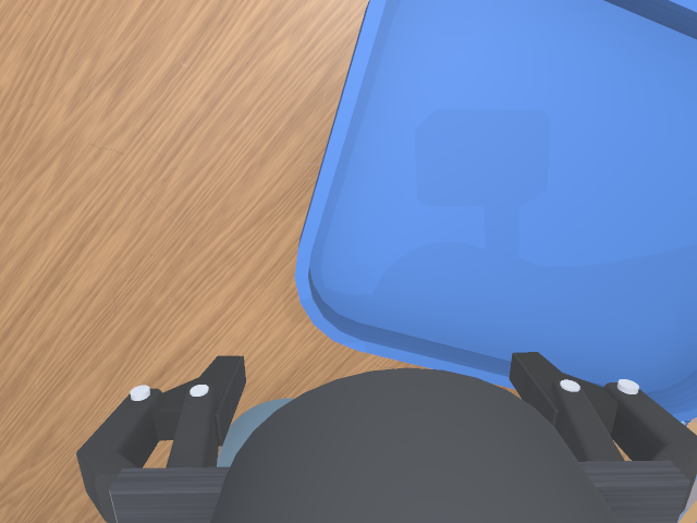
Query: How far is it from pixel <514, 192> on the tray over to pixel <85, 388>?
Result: 9.7 inches.
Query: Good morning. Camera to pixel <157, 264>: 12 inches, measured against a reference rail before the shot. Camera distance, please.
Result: 12 inches.
